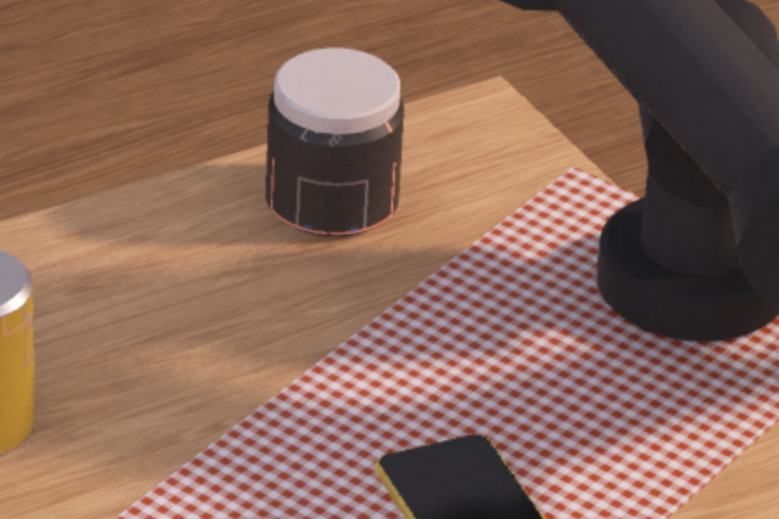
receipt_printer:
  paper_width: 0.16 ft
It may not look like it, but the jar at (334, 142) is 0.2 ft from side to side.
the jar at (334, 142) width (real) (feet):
0.2
